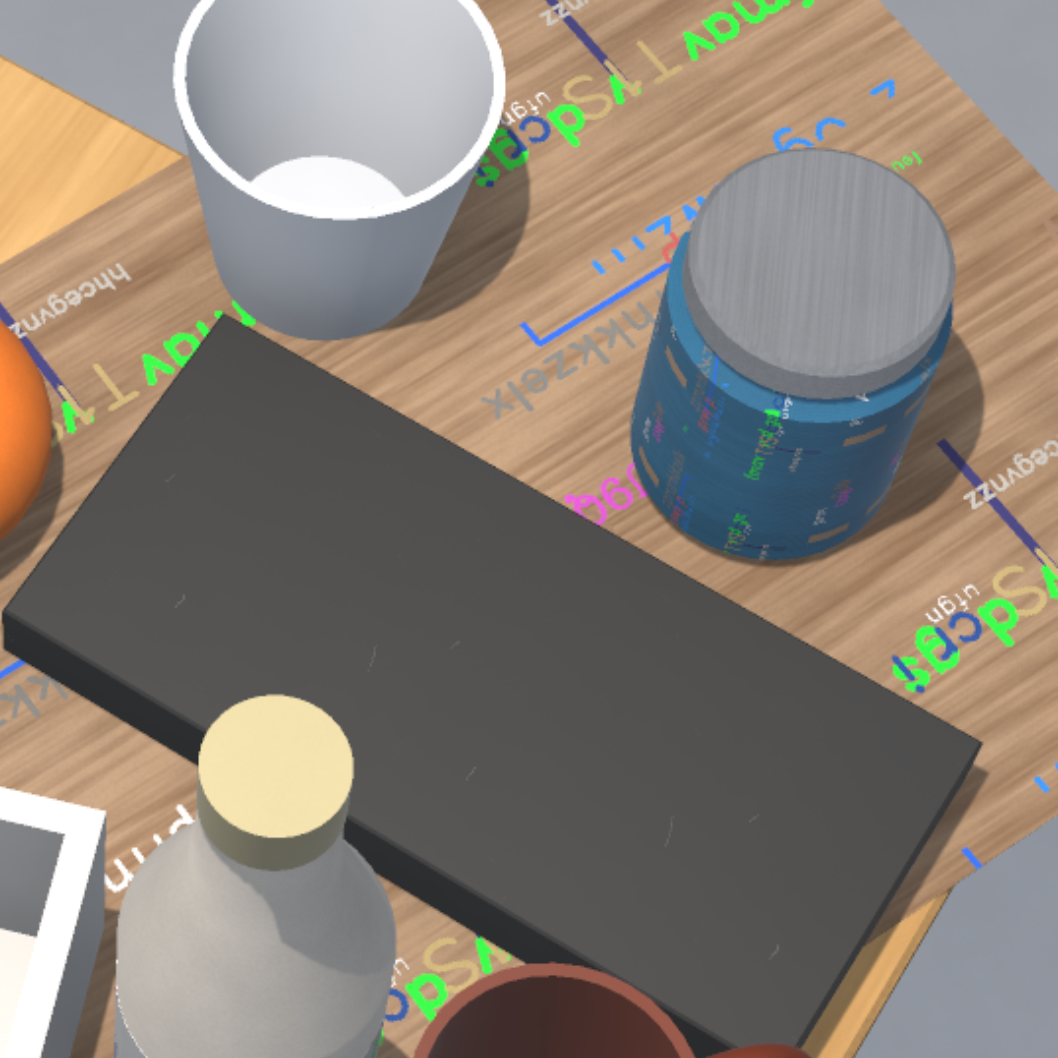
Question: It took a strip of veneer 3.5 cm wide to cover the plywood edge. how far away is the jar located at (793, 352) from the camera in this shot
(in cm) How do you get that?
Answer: Actual size ≈ 6.8 cm
Opposite edges: (661, 301), (920, 404)
Apparent size = sqrt((920 - 661)^2 + (404 - 301)^2) = 279 px
Focal length ≈ 3970 px
Distance = focal length * actual size / apparent size = 3970 * 6.8 / 279 = 96.8 cm
